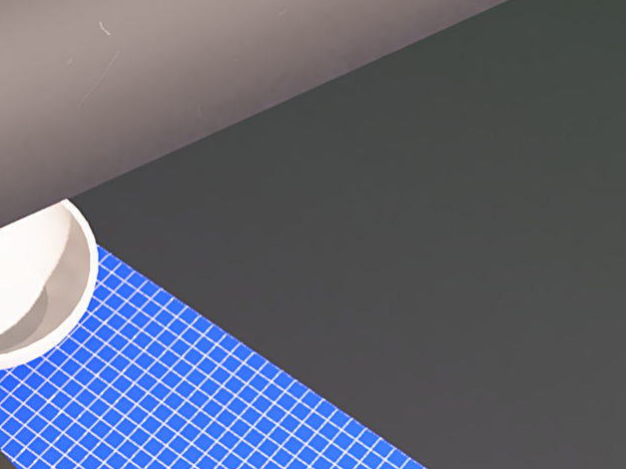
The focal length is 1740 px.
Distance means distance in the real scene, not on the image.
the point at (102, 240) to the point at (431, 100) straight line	36 cm
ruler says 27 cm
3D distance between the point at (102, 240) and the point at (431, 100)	27 cm
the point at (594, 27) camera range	134 cm
